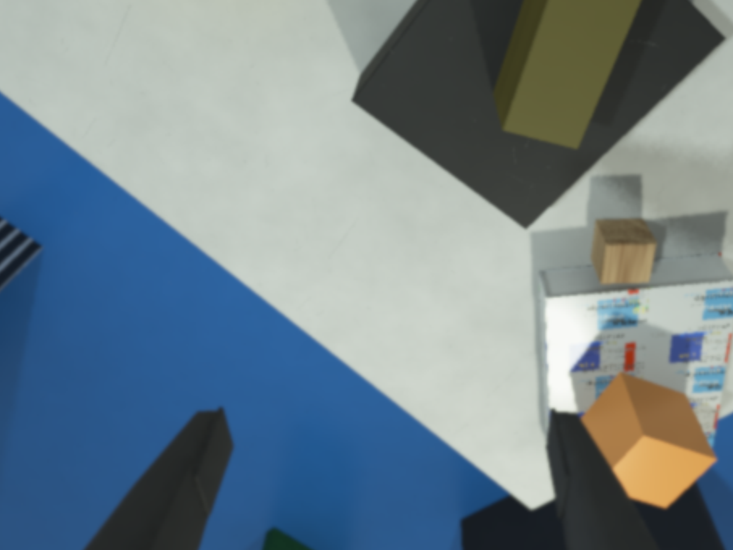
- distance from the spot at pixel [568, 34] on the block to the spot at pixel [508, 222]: 165 mm
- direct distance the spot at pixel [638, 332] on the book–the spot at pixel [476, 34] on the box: 222 mm
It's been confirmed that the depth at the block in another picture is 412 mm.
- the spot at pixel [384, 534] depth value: 2103 mm
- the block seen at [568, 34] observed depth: 217 mm
